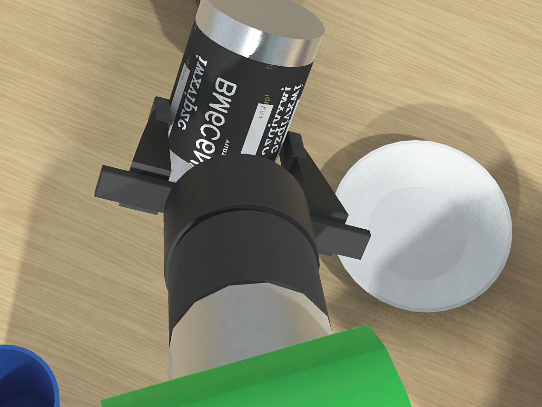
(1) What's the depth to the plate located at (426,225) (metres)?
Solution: 0.901 m
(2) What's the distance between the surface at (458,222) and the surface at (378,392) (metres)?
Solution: 0.566 m
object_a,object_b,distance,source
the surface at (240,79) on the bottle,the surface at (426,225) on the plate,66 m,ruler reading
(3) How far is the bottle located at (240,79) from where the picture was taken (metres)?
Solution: 0.559 m
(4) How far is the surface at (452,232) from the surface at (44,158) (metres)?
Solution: 0.328 m
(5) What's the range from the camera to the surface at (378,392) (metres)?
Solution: 0.35 m
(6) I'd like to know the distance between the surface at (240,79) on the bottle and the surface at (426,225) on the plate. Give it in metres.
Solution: Roughly 0.377 m. The 66 m figure must have the wrong number or unit.
